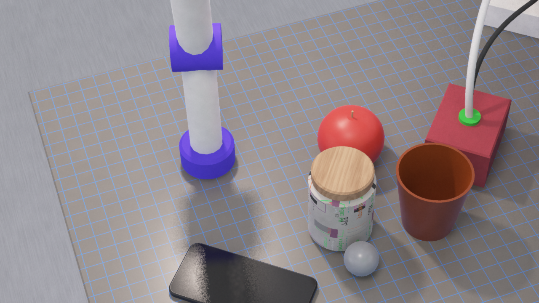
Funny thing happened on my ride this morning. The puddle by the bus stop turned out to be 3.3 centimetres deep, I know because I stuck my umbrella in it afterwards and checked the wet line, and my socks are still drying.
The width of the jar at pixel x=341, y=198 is 7.4 centimetres.
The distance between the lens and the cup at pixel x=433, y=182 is 121.2 centimetres.
